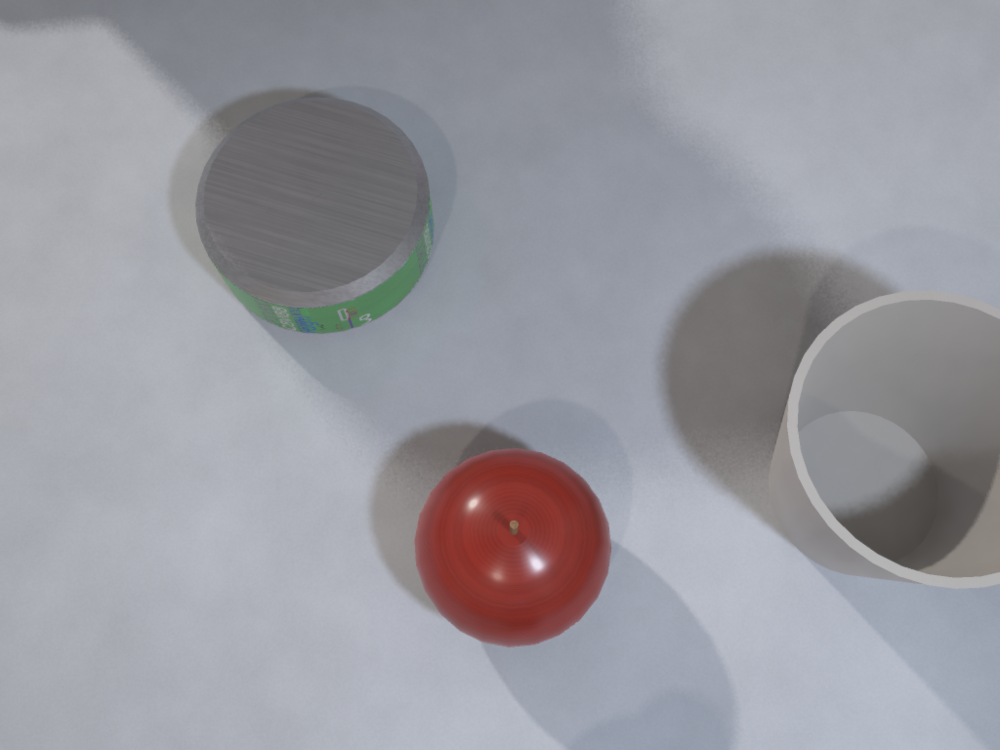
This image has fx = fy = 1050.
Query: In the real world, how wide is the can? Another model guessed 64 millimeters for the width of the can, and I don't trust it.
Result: 83 millimeters
